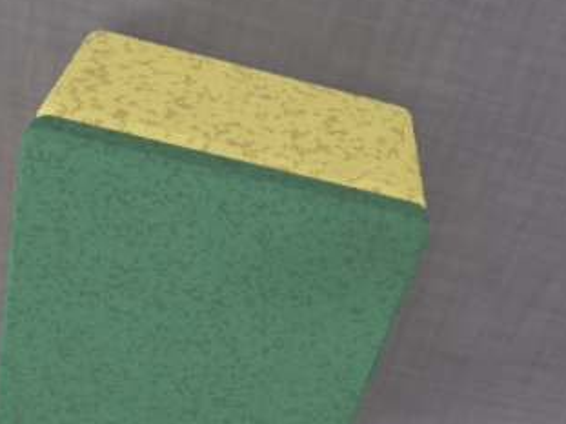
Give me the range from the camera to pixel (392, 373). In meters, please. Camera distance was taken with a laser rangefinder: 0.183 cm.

That 0.183 cm doesn't fit this picture. I'd estimate 0.183 meters.

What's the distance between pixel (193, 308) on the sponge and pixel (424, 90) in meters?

0.055 meters

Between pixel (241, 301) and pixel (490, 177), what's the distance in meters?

0.056 meters

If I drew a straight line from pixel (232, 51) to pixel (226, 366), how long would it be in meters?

0.052 meters

